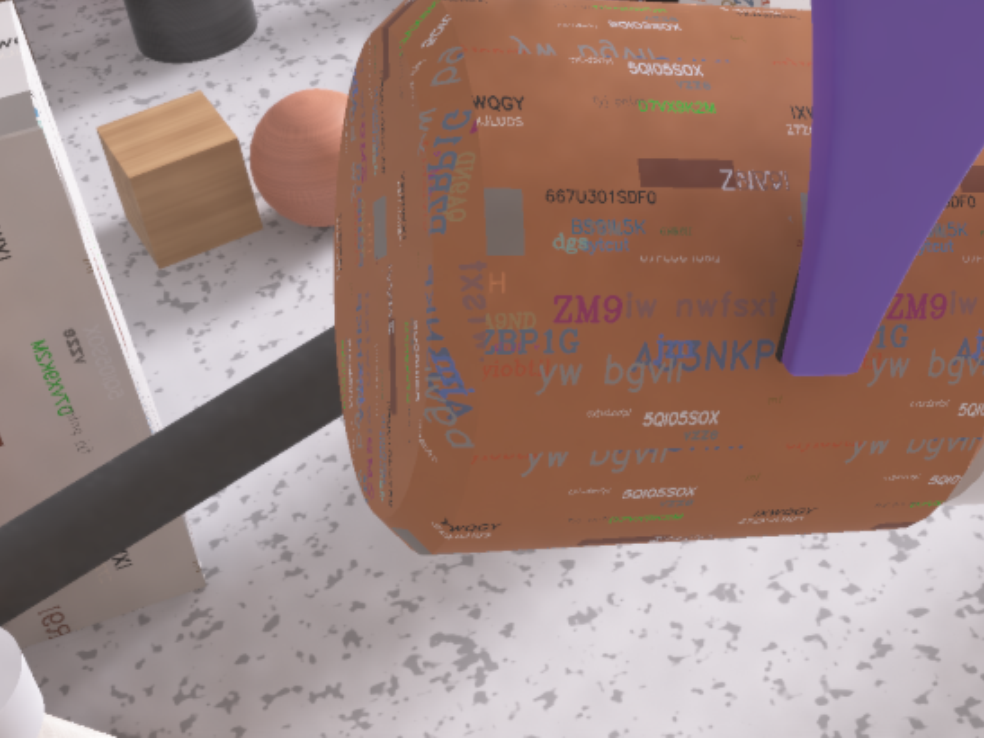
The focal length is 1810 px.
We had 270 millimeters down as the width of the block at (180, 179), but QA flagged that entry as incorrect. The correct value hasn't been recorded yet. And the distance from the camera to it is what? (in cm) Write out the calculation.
True size: about 5.2 cm
Endpoints: (122, 200), (242, 157)
Apparent size = sqrt((242 - 122)^2 + (200 - 157)^2) = 127 px
Depth = focal length * true size / apparent size = 1810 * 5.2 / 127 = 74.1 cm
